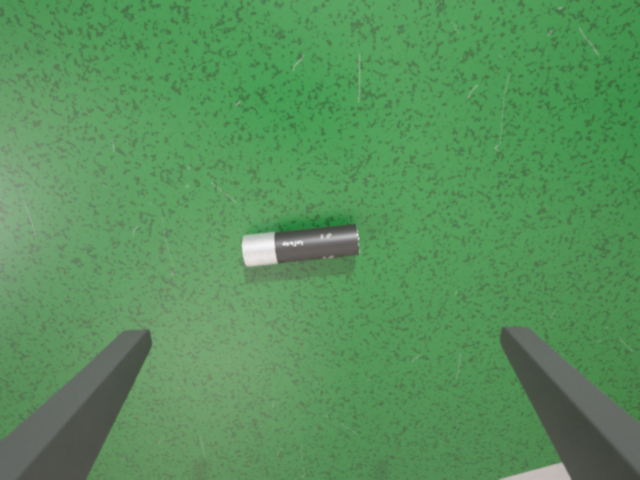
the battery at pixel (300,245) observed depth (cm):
22.8
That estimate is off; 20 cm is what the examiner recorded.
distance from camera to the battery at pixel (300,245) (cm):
20
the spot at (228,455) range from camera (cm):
28.2
